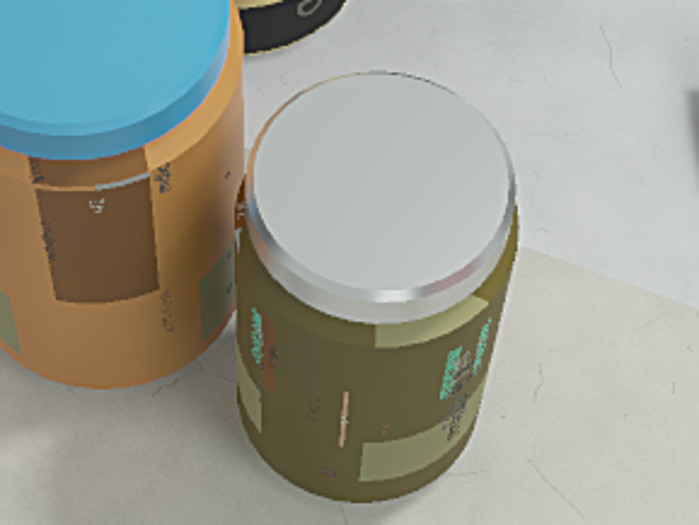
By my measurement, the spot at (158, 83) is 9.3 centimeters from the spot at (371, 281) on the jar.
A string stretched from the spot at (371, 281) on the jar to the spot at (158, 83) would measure 9.3 centimeters.
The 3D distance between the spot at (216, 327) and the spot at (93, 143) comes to 16.6 centimeters.
